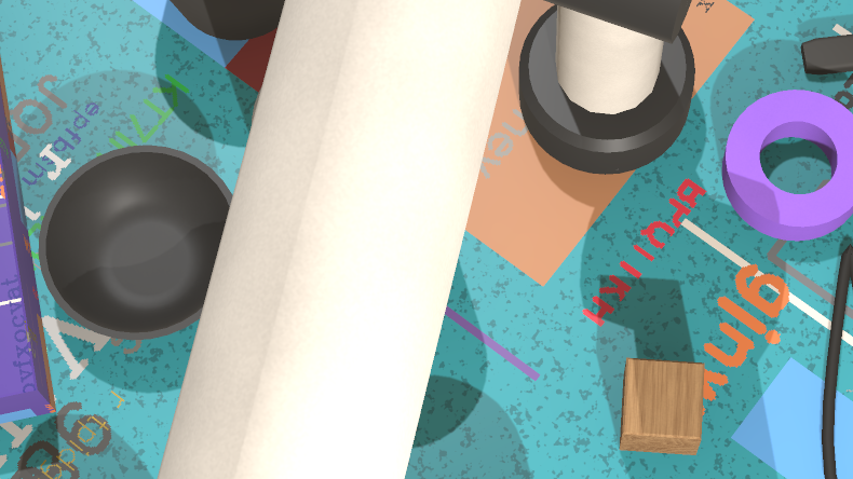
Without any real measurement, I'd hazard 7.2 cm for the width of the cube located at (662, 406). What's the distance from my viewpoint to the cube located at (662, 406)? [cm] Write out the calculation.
True size: about 3.1 cm
Endpoints: (622, 404), (702, 408)
Size in pixels = sqrt((702 - 622)^2 + (408 - 404)^2) = 80 px
Focal length: about 2230 px
Distance = focal length * true size / size in pixels = 2230 * 3.1 / 80 = 86.4 cm
